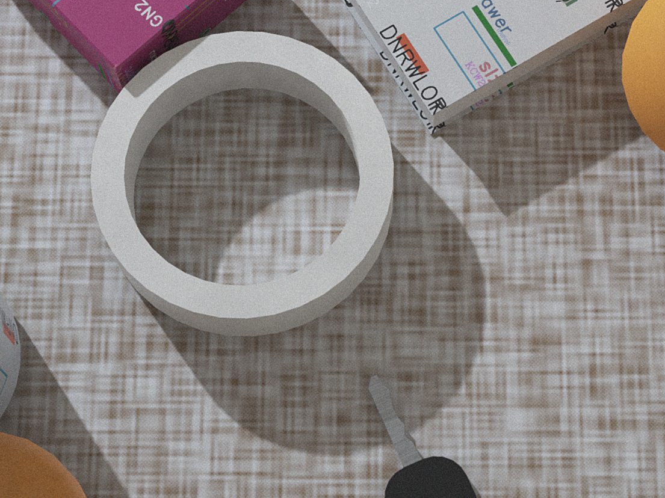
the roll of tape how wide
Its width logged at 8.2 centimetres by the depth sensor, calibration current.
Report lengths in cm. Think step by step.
Real span ~ 8.2 cm (given)
There's nothing to calculate: the width is 8.2 cm.
